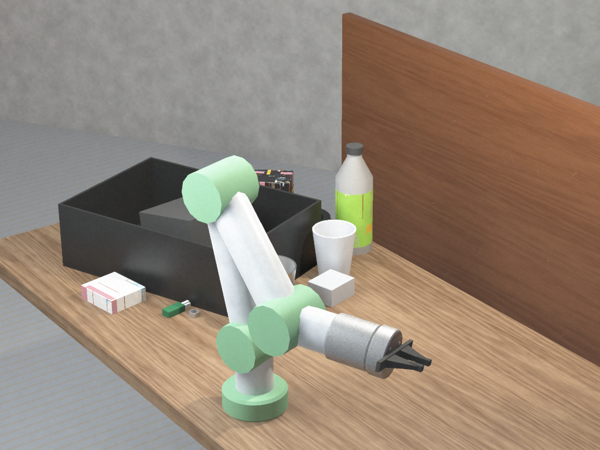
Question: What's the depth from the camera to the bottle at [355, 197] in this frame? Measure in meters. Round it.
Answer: Roughly 2.6 meters from the viewpoint.

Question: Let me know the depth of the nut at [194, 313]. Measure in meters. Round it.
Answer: Depth: 2.5 meters.

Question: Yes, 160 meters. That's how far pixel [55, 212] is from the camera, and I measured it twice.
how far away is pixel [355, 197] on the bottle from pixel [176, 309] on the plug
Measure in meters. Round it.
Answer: That's roughly 0.4 meters.

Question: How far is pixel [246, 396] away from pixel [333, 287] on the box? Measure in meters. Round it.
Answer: Straight line: 0.4 meters.

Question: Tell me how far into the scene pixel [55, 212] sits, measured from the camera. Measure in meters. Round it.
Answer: About 4.9 meters, going by the photo. Is 160 meters a typo?

